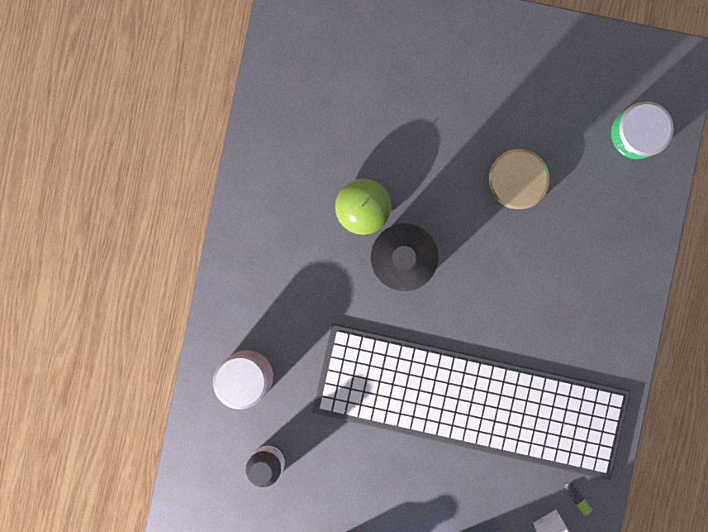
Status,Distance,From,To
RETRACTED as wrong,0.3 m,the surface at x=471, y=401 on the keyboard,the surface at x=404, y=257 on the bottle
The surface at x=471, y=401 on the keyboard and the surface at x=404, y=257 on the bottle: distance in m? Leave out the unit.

0.37

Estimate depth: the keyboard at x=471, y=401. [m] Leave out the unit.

2.54

